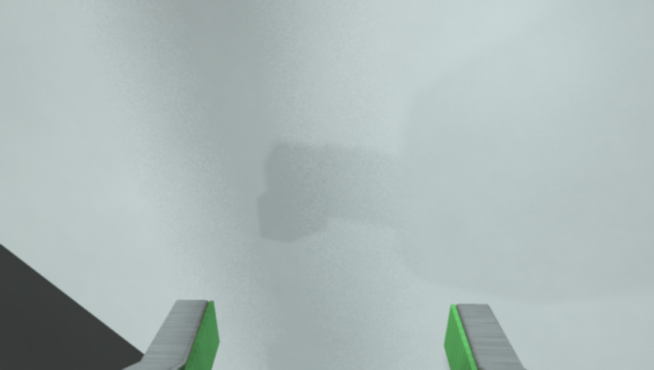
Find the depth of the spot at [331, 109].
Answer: 5.1 in
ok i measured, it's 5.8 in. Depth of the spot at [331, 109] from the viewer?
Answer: 5.8 in
